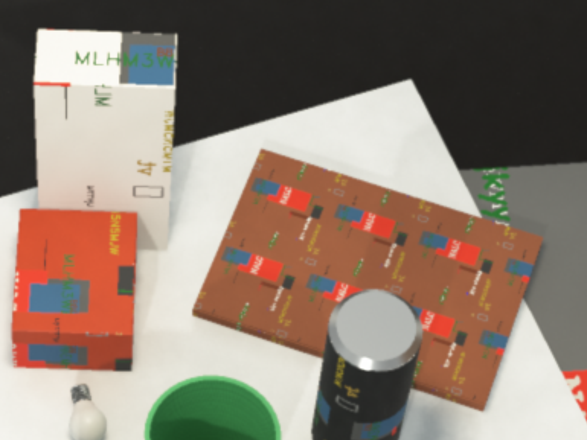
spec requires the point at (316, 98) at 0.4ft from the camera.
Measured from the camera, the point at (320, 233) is 5ft away.
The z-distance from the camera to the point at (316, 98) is 6.8ft.
